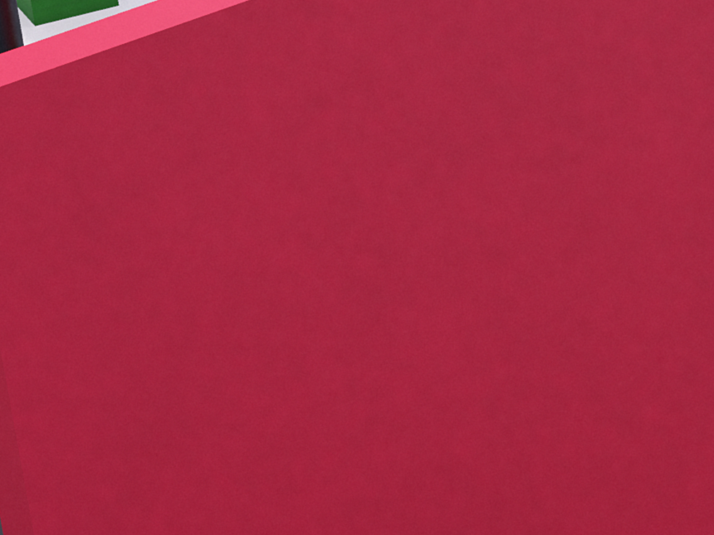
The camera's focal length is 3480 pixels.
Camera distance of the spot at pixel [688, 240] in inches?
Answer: 40.2
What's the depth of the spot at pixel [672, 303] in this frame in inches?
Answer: 40.3
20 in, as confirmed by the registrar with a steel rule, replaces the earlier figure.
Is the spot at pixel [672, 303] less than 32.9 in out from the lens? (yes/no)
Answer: yes
